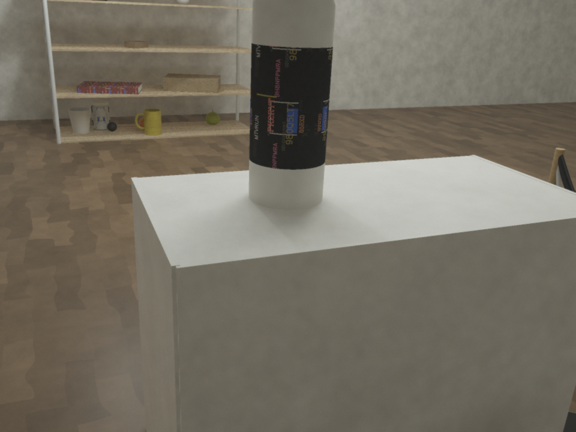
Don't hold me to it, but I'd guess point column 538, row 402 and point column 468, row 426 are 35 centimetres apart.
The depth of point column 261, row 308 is 44.8 centimetres.
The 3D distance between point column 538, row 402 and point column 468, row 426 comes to 9.7 centimetres.
